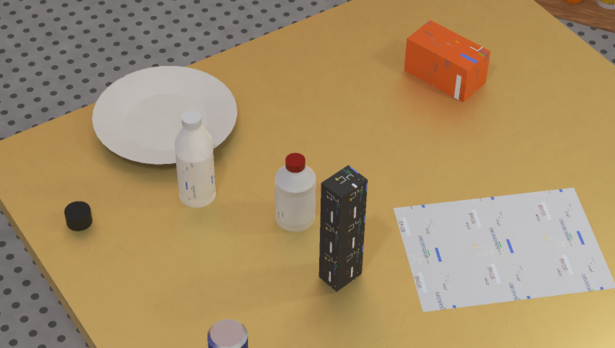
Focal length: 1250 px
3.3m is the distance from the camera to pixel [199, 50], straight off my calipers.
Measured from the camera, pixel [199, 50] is 3.3m away.
